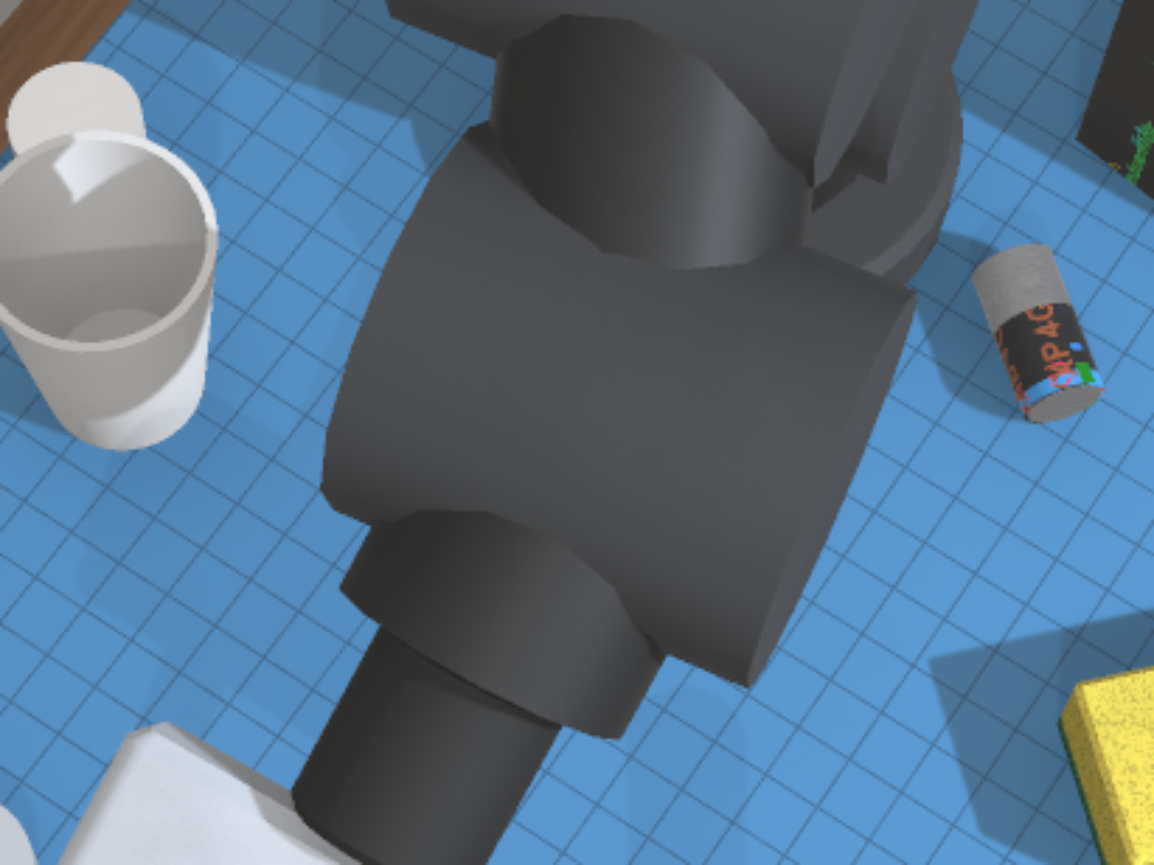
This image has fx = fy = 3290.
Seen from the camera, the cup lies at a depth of 101.3 centimeters.
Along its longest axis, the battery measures 5.5 centimeters.
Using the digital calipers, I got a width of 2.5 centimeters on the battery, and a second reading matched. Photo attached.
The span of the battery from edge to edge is 2.5 centimeters.
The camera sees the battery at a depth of 101.9 centimeters.
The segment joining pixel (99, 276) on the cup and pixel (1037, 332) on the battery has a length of 29.2 centimeters.
